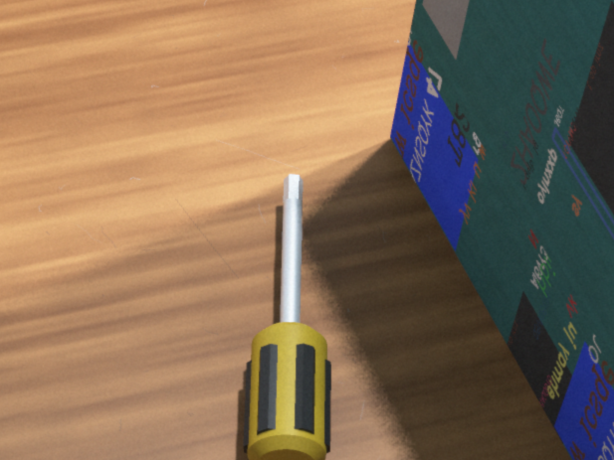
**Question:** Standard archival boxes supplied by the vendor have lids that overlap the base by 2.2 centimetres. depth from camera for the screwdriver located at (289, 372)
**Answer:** 59.4 centimetres

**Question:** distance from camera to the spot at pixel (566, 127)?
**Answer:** 55.3 centimetres

